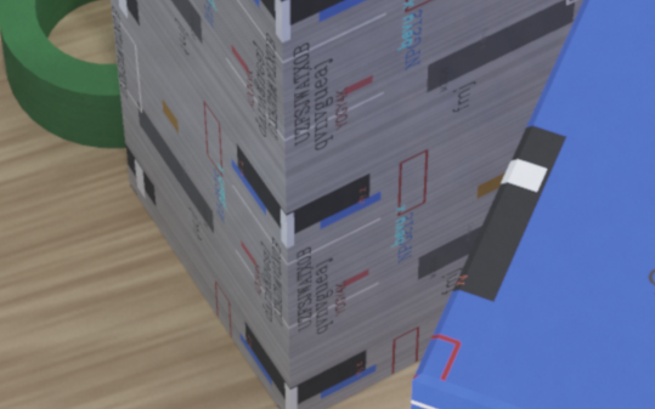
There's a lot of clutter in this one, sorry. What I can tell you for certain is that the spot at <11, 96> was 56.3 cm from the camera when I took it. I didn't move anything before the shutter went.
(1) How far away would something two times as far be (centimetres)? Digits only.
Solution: 112.6
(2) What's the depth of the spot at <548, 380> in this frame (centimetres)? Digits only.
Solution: 28.9
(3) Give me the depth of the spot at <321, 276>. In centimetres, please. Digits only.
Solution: 48.4
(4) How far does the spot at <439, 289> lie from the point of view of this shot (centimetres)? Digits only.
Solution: 51.1
